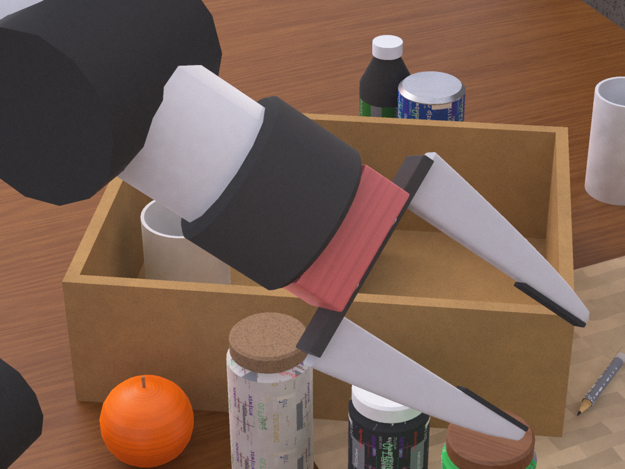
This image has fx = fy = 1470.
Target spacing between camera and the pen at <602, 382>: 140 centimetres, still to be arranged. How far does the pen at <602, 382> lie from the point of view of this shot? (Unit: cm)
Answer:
122.8 centimetres
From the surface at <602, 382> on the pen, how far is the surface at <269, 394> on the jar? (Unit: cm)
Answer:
31.6 centimetres
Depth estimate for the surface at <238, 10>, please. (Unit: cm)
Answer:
188.7 centimetres
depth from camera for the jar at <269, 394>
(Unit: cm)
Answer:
106.8 centimetres
